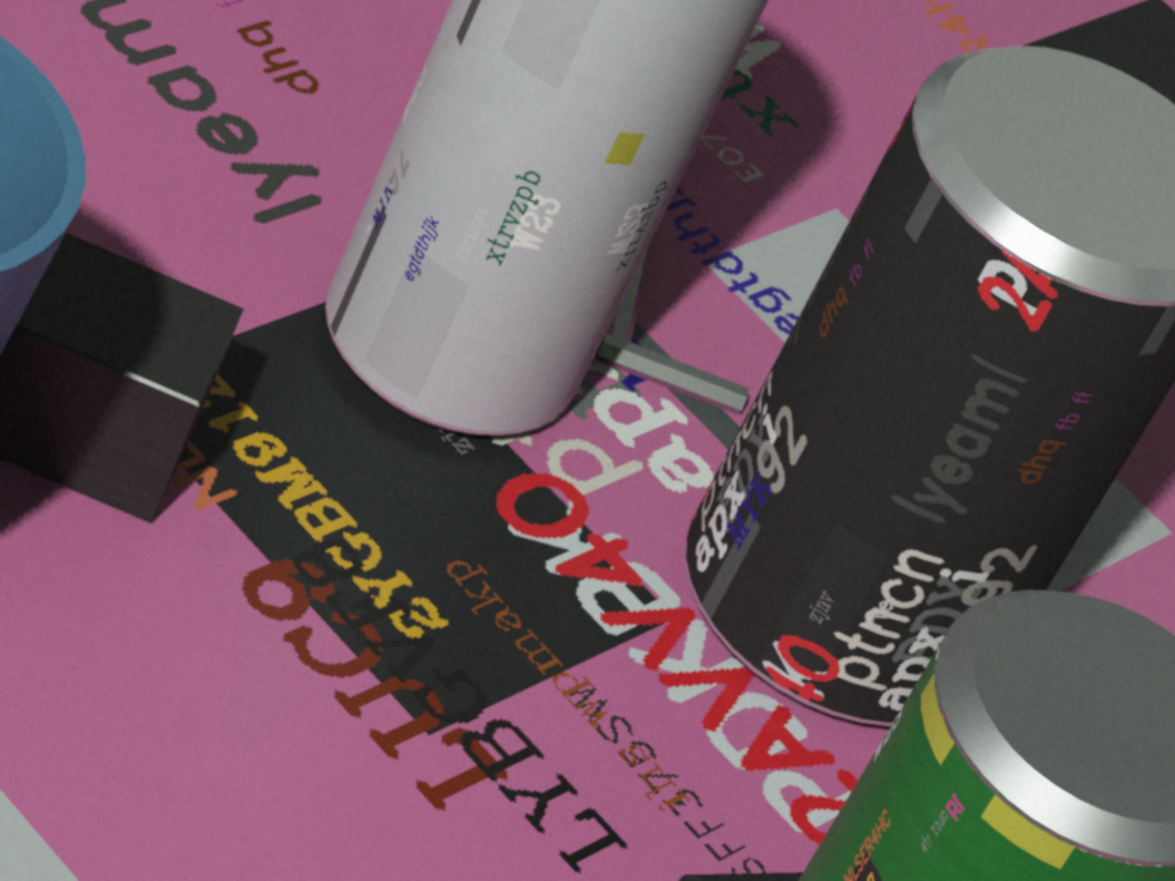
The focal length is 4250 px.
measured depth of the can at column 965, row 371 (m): 0.75
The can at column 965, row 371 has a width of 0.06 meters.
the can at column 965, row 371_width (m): 0.06
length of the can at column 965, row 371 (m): 0.12
